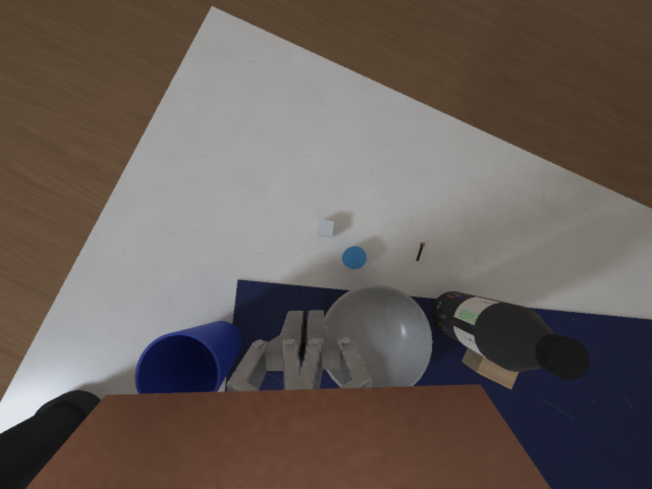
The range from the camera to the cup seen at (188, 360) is 0.353 metres.
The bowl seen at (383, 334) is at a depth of 0.387 metres.
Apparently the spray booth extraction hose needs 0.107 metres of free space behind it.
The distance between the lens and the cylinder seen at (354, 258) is 0.377 metres.
